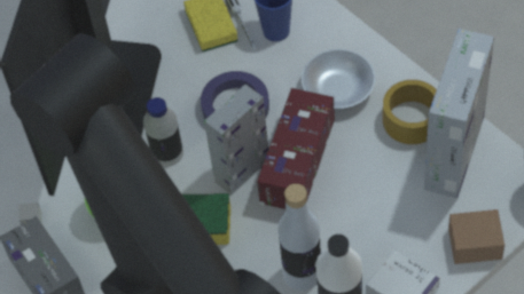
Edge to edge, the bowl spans 0.4ft.
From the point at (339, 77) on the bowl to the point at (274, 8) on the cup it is 0.5ft.
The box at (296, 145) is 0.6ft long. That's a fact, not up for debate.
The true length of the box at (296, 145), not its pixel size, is 0.6ft.
